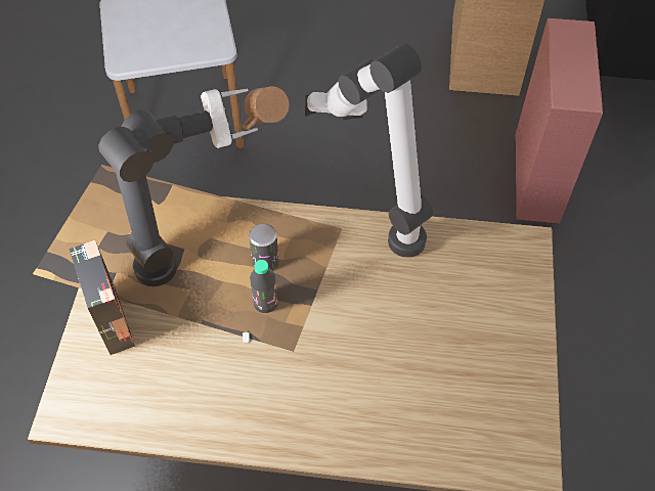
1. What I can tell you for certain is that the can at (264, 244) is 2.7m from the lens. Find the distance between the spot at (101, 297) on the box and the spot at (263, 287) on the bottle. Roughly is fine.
around 0.5m
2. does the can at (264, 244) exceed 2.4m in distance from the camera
yep
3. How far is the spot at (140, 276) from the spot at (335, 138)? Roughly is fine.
around 1.9m
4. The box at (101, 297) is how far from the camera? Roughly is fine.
around 2.4m
